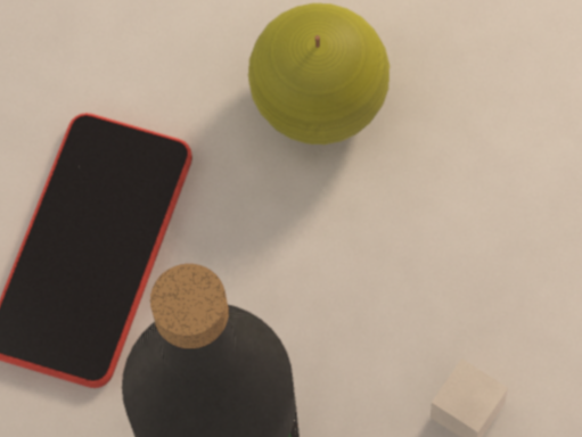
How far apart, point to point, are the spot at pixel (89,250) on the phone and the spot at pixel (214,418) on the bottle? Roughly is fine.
0.27 m

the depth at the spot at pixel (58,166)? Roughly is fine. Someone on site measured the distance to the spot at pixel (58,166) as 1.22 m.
1.22 m

